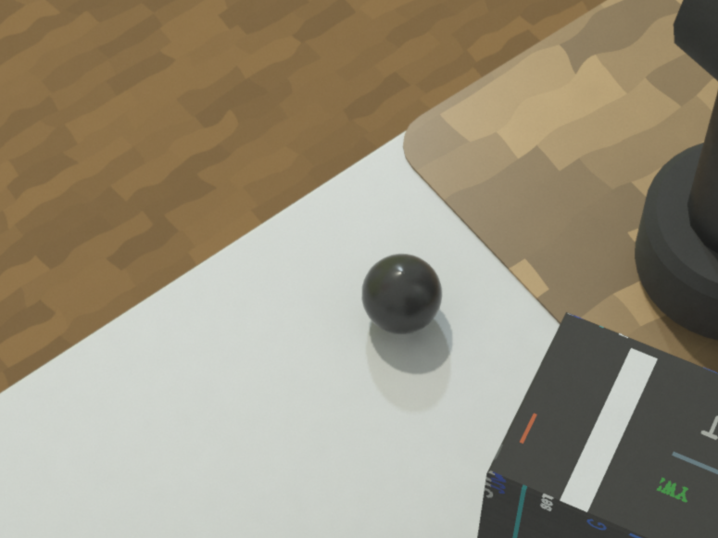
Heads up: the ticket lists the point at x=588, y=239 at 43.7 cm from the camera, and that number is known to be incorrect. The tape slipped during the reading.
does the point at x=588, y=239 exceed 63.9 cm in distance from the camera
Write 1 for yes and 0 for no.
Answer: 1
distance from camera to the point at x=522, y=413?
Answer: ~53.7 cm.
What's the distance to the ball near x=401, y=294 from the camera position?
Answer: ~71.5 cm.
